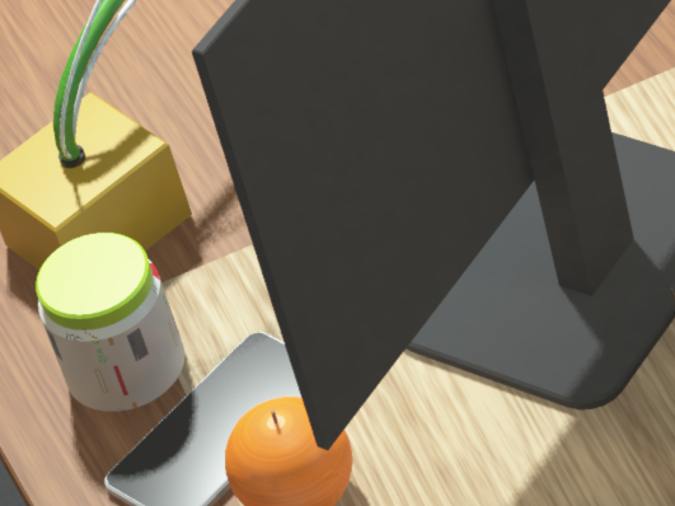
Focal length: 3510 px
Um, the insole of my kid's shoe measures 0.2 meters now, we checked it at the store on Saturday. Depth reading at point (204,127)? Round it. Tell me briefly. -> The depth at point (204,127) is 2.5 meters.
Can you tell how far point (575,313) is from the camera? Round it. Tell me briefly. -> The depth at point (575,313) is 2.3 meters.
